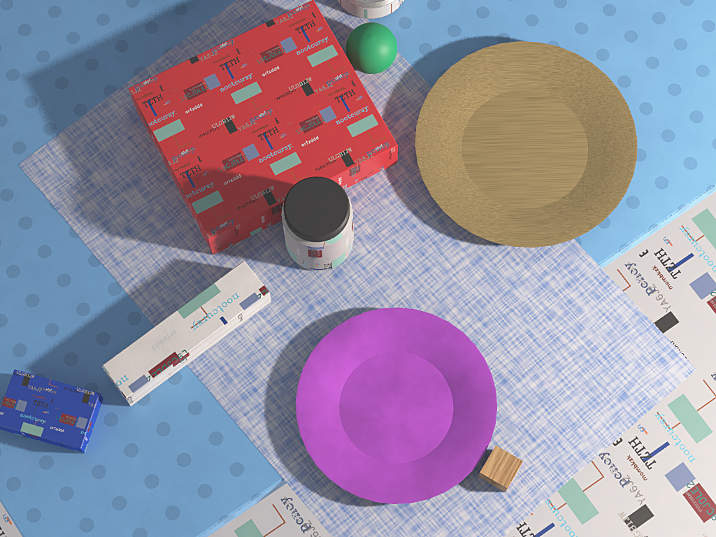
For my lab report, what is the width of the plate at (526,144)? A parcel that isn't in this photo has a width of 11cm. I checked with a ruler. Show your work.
Depth ≈ 184.2 cm
Edges: (415, 144), (636, 144)
Span in the image = 636 - 415 = 221 px
Focal length ≈ 1700 px
Real span = depth · span in the image / focal length = 184.2 · 221 / 1700 = 23.9 cm
